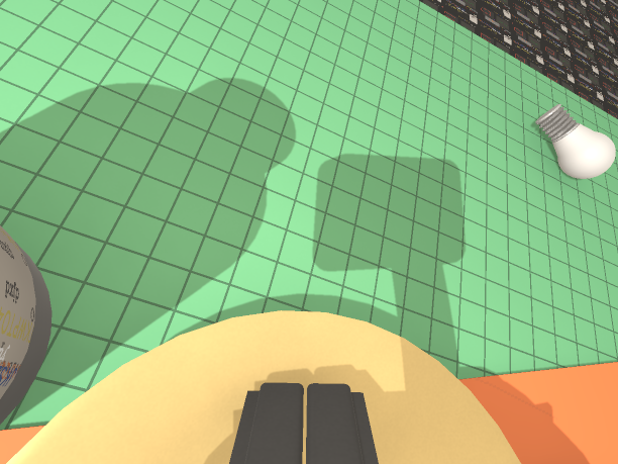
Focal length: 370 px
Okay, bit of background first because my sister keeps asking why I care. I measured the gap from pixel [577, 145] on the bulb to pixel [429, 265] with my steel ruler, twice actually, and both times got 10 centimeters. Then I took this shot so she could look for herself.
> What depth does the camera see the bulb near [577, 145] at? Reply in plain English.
It's 16.7 centimeters away.
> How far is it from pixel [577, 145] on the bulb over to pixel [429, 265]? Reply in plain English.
Based on your figure, 10 centimeters.
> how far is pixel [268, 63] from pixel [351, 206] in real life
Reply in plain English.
6.2 centimeters
